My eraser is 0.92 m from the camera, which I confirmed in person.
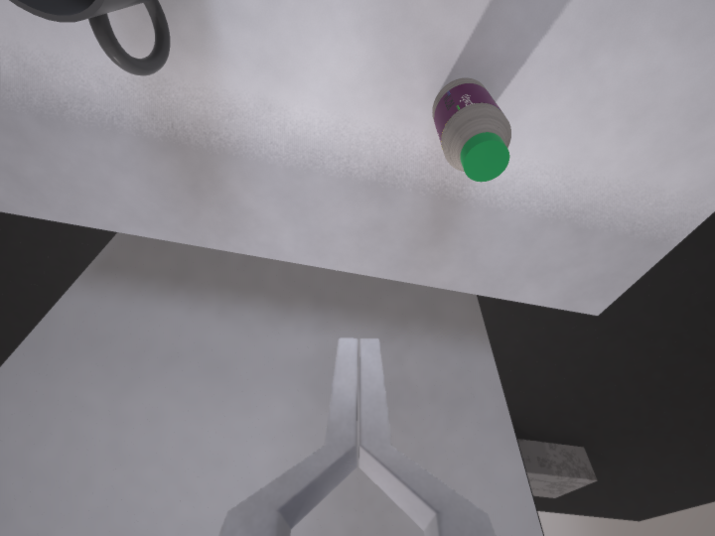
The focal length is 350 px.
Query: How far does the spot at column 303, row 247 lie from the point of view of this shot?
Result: roughly 0.43 m
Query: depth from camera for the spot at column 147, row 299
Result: roughly 0.69 m
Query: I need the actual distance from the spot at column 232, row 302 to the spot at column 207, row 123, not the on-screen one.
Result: roughly 0.47 m
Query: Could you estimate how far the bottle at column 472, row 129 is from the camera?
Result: roughly 0.24 m
